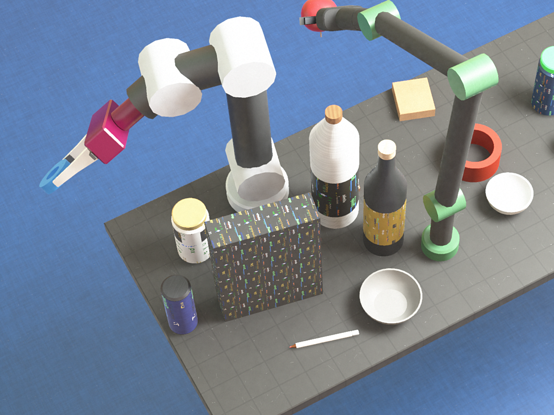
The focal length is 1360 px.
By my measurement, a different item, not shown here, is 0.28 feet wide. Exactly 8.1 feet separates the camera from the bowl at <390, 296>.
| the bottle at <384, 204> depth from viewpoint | 7.8 feet |
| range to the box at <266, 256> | 7.6 feet |
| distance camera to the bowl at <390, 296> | 8.1 feet |
